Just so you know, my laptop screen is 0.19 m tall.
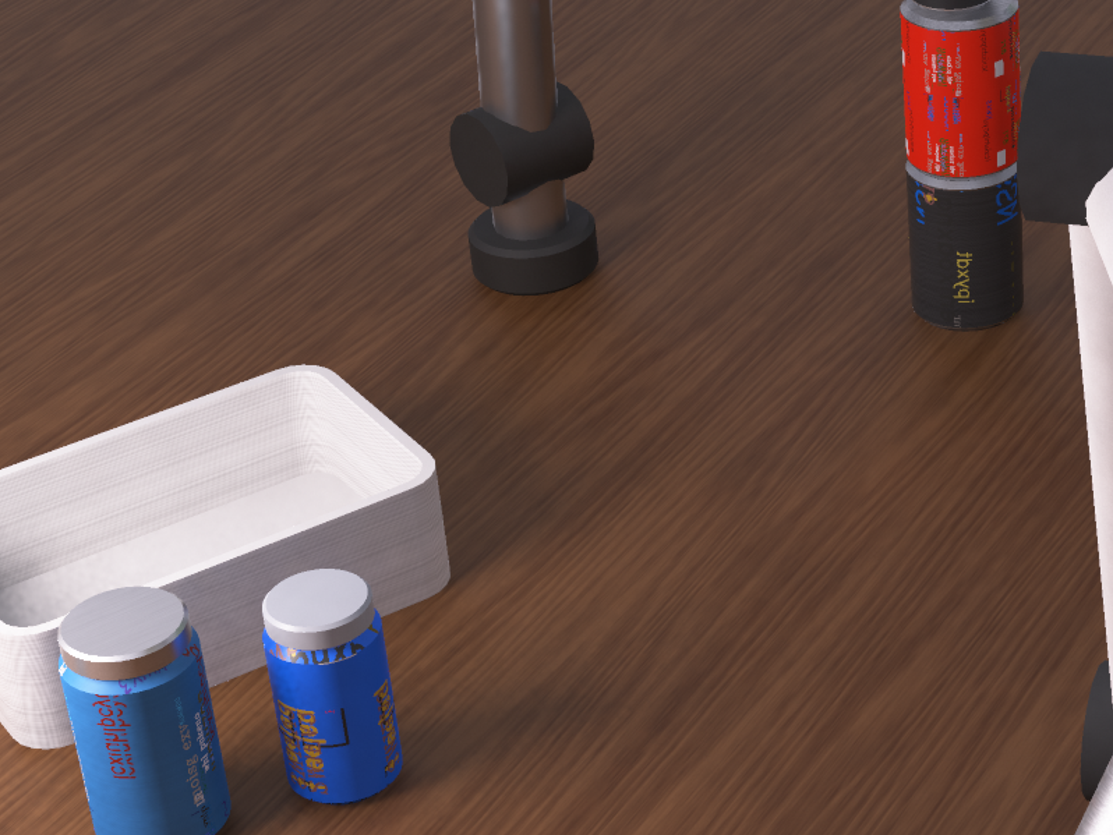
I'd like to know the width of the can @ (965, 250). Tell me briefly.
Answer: Just about 0.07 m.
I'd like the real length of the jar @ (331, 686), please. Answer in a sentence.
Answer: That's around 0.12 m.
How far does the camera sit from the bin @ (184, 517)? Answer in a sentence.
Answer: I'd say 1.85 m.
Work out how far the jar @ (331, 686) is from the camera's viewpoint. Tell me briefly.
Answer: Somewhere near 1.56 m.
